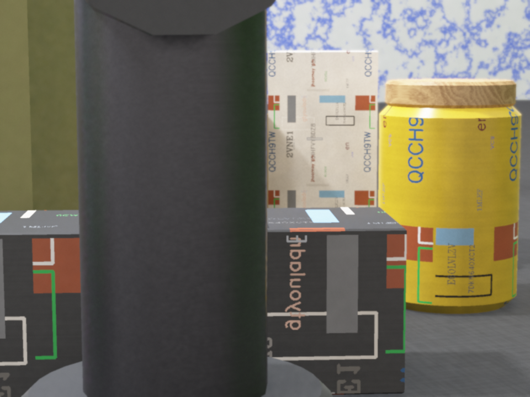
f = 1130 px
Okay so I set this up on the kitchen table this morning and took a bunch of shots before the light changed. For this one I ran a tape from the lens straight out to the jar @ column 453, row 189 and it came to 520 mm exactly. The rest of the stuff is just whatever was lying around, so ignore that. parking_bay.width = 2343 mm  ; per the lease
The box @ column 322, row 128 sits 632 mm from the camera.
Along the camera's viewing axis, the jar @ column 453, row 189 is 520 mm out.
